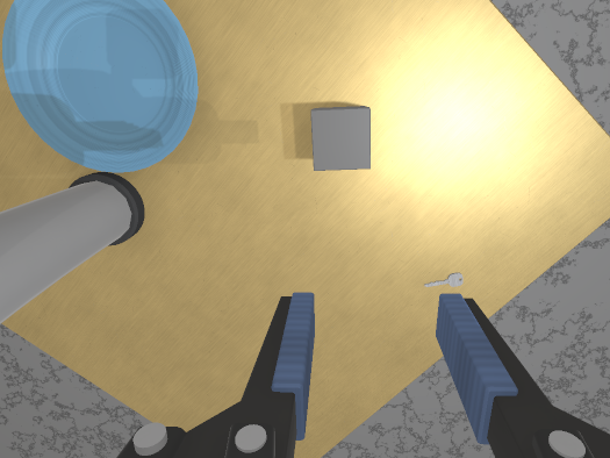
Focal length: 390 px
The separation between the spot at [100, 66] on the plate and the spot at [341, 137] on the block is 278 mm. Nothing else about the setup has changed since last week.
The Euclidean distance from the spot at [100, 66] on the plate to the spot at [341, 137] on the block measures 278 mm.
